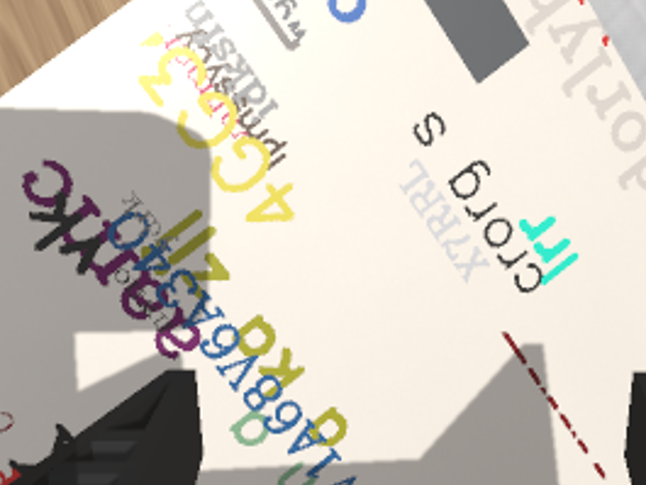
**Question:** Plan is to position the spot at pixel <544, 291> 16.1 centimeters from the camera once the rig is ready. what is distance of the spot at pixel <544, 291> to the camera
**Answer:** Approx. 21.1 centimeters.

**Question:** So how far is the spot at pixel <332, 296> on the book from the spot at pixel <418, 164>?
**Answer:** Approx. 2.9 centimeters.

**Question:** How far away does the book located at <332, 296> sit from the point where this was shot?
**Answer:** Approx. 20.2 centimeters.

